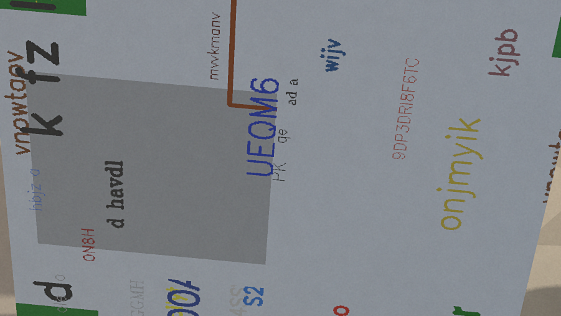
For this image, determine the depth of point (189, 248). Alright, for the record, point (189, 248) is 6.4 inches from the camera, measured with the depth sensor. Depth: 6.4 inches.
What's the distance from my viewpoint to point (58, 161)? The camera is 6.1 inches from point (58, 161).
